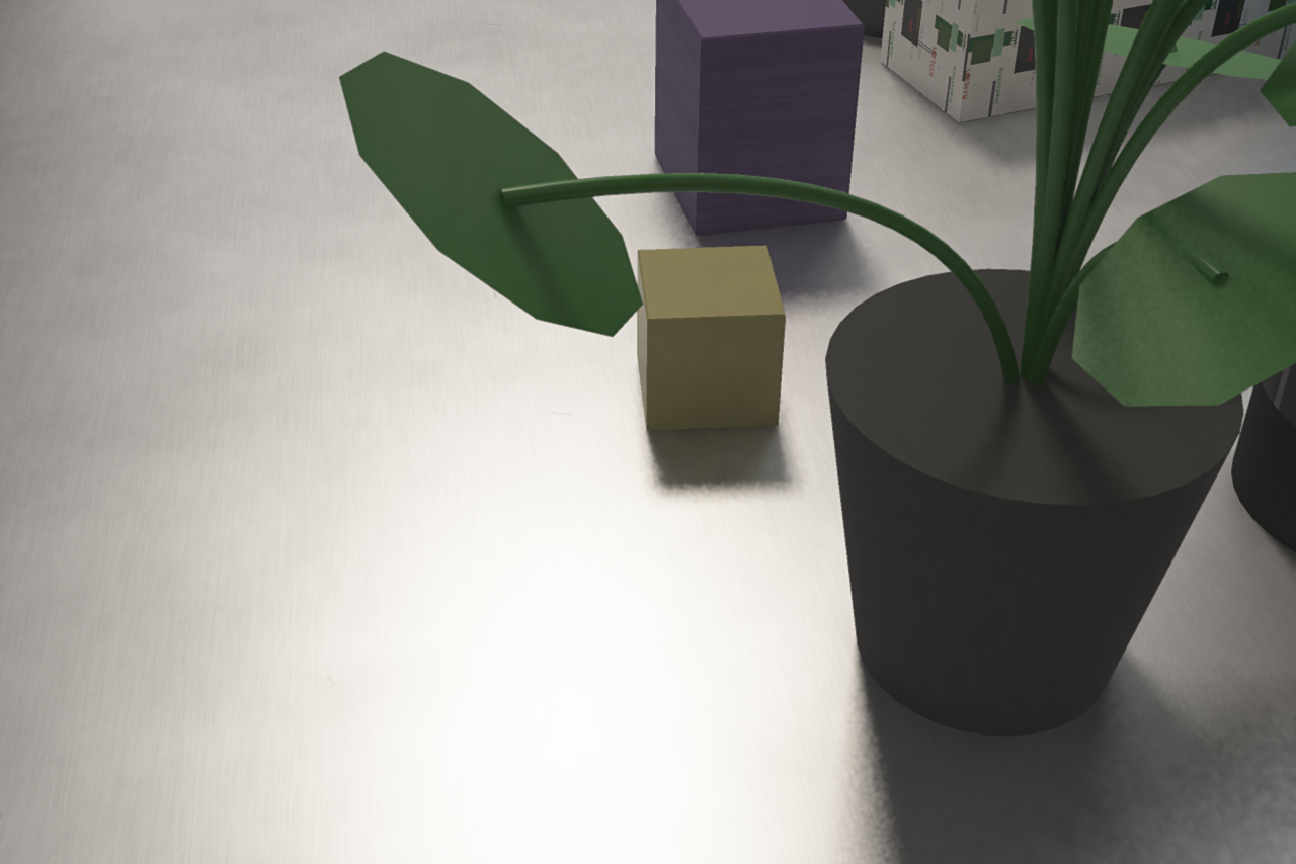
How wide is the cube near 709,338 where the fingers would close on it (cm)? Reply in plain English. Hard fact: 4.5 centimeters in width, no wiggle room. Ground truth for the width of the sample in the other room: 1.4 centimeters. The span of the cube near 709,338 from edge to edge is 4.5 centimeters.
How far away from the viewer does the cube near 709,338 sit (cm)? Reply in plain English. The range from the camera to the cube near 709,338 is 49.1 centimeters.
